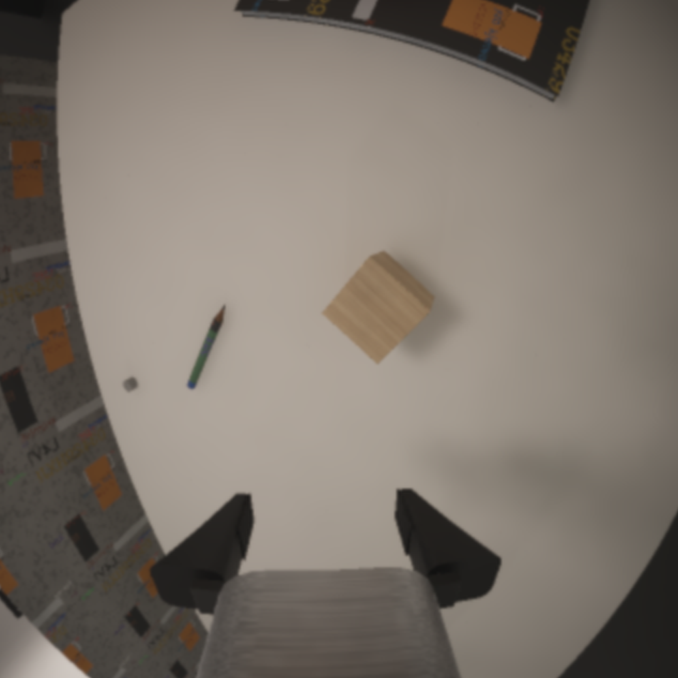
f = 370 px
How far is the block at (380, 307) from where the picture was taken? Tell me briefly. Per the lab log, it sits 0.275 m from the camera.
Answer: Depth: 0.275 m.
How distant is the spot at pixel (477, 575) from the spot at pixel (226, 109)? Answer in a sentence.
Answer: It comes to 0.424 m.
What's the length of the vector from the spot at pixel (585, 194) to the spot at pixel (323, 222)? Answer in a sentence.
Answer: It comes to 0.233 m.
